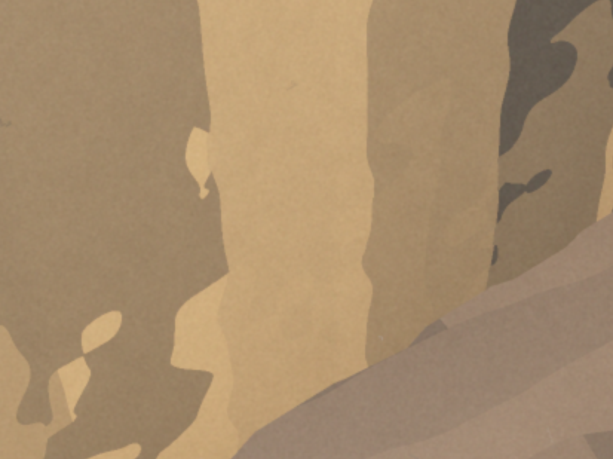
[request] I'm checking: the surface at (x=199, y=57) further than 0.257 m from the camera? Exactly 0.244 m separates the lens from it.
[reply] no
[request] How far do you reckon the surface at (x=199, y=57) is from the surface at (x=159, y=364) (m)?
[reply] around 0.07 m
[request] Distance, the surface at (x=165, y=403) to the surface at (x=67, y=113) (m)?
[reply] around 0.082 m
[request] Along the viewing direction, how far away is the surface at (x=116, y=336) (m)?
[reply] around 0.277 m
